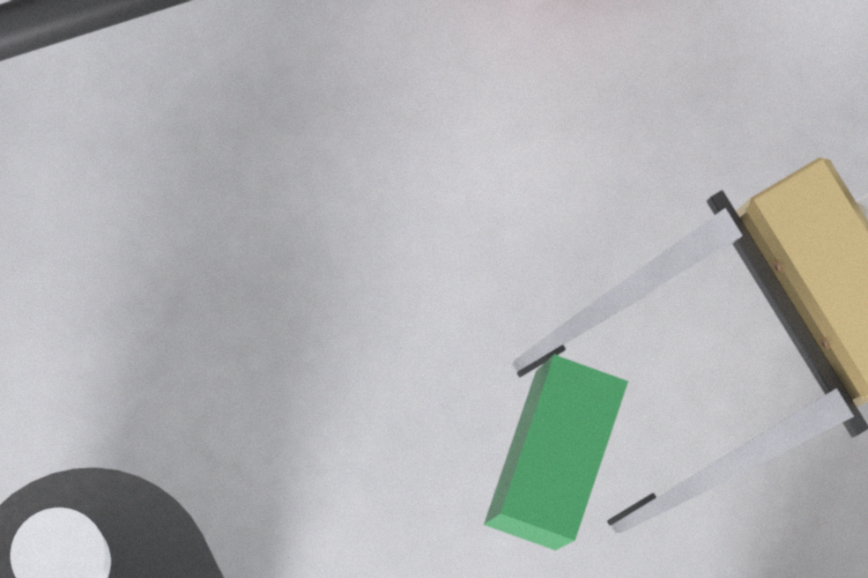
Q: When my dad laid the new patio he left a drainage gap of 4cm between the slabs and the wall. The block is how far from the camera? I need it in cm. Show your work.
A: Physical size ≈ 7.0 cm
Opposite edges: (526, 540), (584, 366)
Apparent size = √((584 - 526)² + (540 - 366)²) = 183 px
Focal length ≈ 3220 px
Distance = focal length · physical size / apparent size = 3220 · 7.0 / 183 = 123.2 cm
